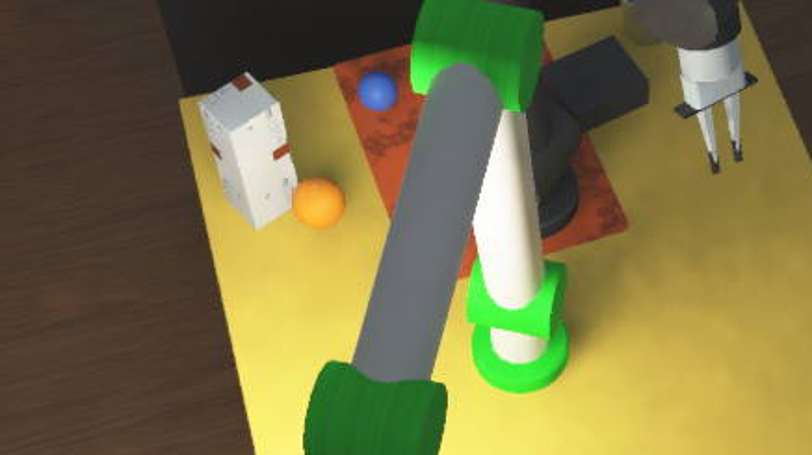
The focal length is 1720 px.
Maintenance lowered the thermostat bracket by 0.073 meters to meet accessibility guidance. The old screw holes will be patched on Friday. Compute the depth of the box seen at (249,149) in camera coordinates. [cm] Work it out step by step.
Physical size ~ 10.4 cm
Edge pixels: (215, 162), (287, 141)
Size in pixels = sqrt((287 - 215)**2 + (162 - 141)**2) = 75 px
Depth = focal length * physical size / size in pixels = 1720 * 10.4 / 75 = 238.5 cm
